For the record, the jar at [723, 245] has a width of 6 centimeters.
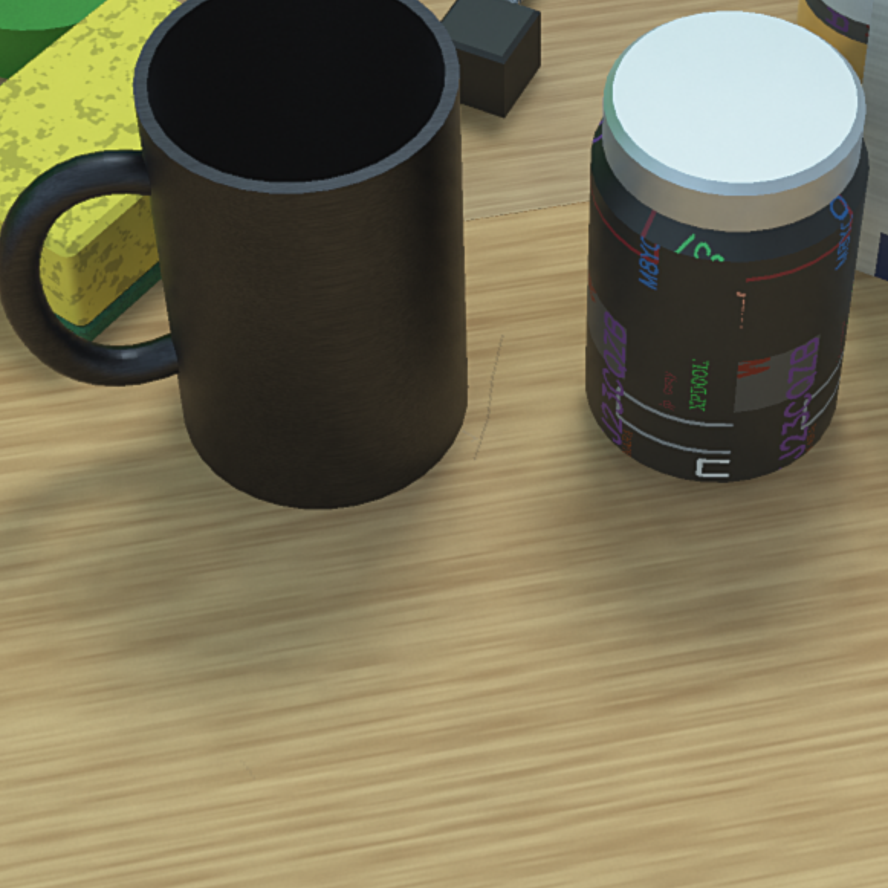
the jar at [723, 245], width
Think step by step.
Real span = 6.0 cm (given)
So the width is 6.0 cm.
